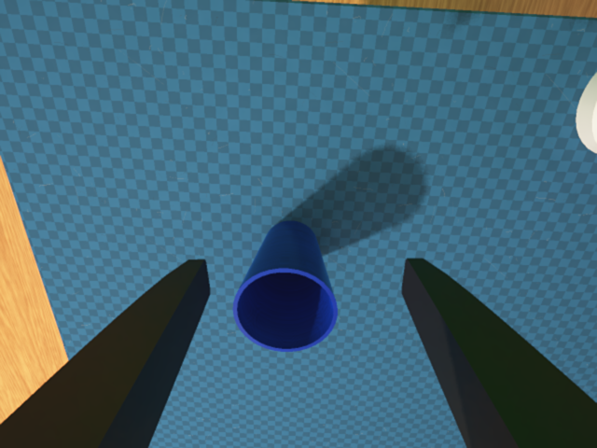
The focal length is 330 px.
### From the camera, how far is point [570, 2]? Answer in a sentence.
The range from the camera to point [570, 2] is 83.4 cm.

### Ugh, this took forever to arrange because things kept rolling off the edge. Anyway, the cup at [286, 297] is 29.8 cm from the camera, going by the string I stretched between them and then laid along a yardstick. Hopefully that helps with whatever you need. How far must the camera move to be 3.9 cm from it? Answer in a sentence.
It works out to 25.9 cm.

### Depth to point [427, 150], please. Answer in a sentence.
The z-distance from the camera to point [427, 150] is 28.8 cm.

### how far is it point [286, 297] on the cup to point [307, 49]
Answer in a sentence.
The straight-line distance between point [286, 297] on the cup and point [307, 49] is 20.7 cm.

